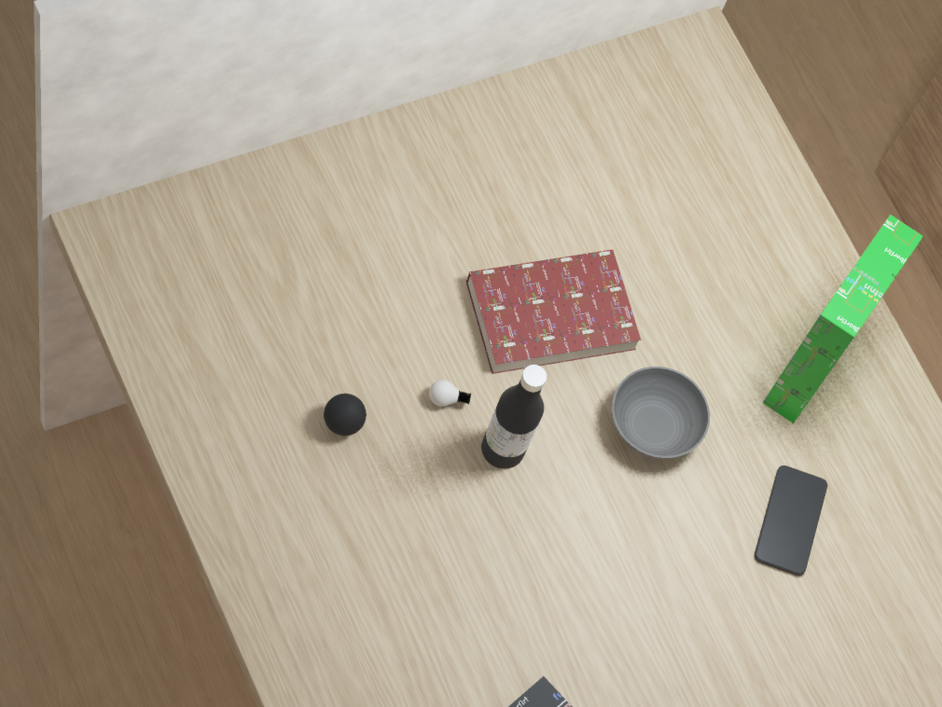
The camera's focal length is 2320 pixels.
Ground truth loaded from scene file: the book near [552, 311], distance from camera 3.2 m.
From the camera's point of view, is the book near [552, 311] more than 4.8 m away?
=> No.
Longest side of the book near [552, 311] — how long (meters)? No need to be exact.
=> 0.2
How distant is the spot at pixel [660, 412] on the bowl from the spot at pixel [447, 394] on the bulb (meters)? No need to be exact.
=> 0.3
